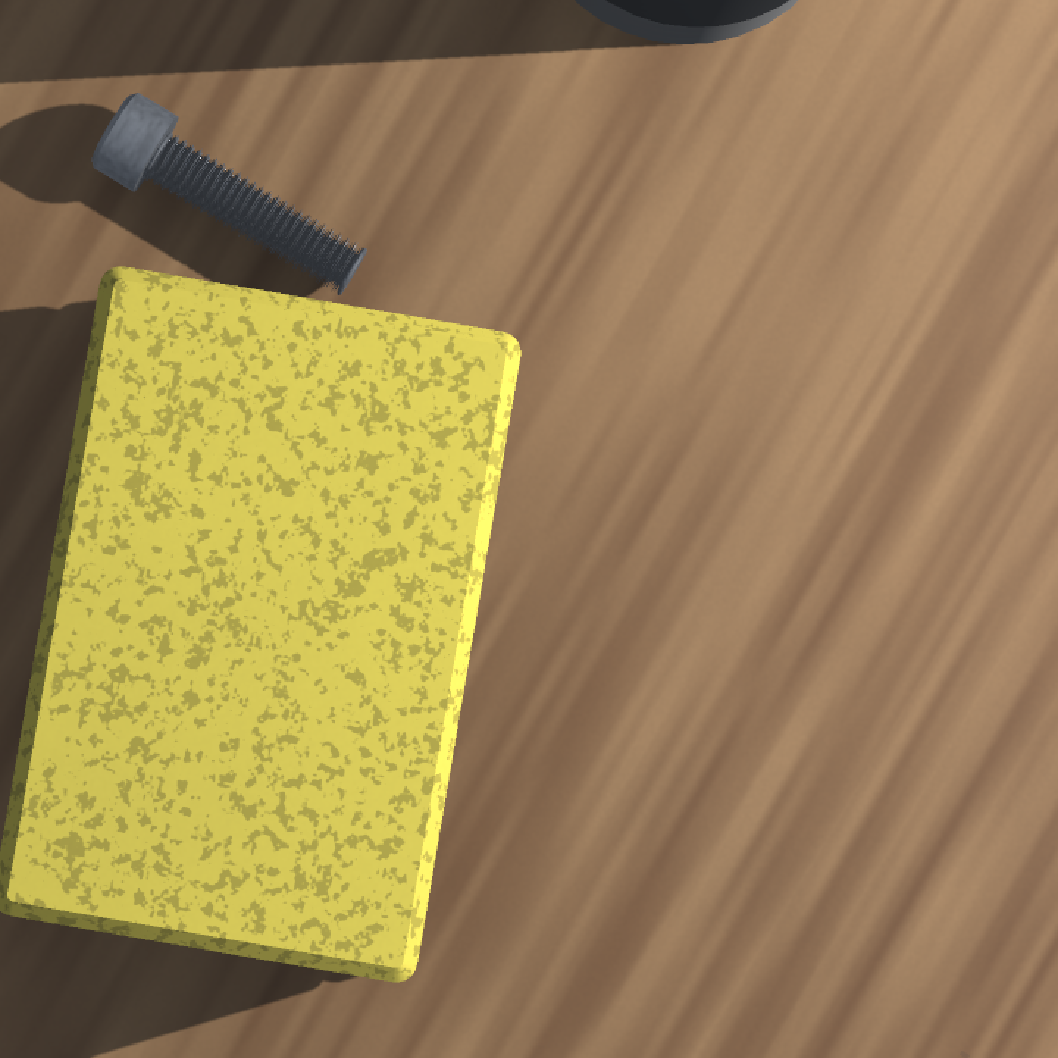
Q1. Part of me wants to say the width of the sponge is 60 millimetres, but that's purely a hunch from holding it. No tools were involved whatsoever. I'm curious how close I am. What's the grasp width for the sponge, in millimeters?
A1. 57 millimetres

